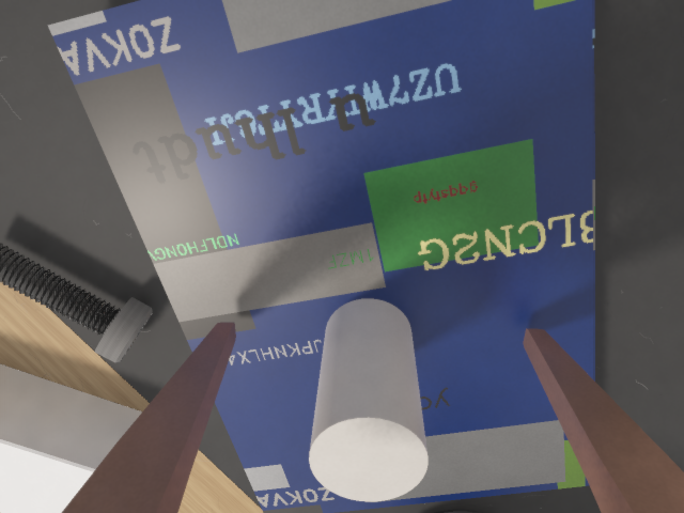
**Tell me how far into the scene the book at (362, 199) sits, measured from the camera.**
It's 0.146 m away.

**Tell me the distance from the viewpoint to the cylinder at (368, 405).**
Somewhere near 0.119 m.

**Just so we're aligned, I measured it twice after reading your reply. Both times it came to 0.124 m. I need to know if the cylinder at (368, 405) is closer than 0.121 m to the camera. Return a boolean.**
False

